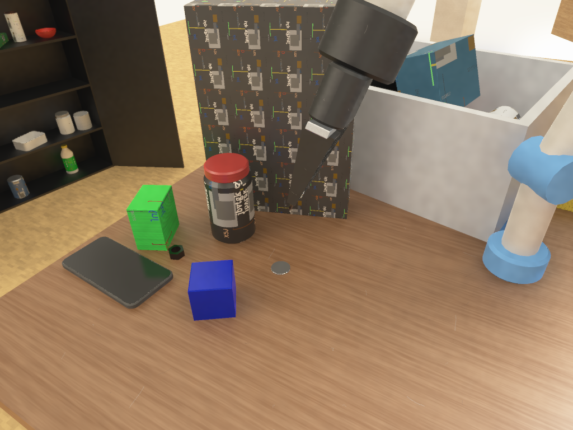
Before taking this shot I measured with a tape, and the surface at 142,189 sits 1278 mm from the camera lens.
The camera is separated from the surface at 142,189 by 1278 mm.
